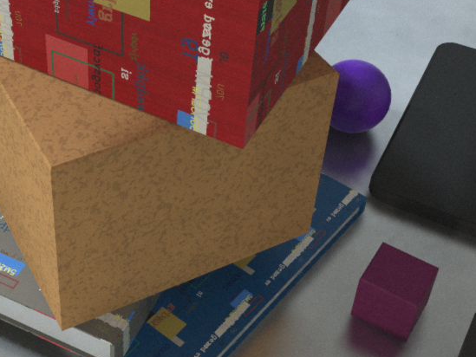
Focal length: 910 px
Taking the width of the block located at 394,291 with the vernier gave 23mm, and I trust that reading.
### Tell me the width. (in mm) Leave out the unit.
23

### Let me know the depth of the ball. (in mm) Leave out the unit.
382

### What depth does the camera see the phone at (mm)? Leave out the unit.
388

